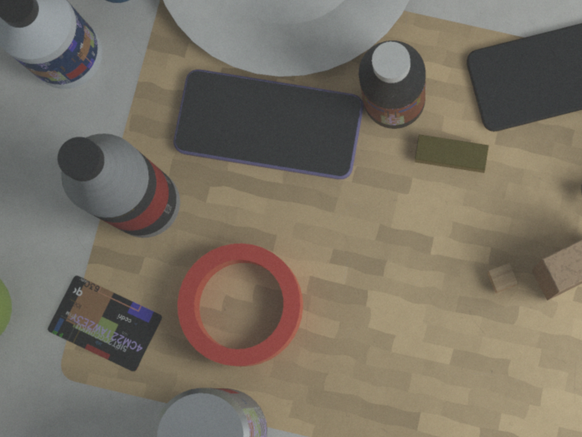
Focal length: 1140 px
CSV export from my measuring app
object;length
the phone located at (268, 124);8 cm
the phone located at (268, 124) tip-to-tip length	8 cm
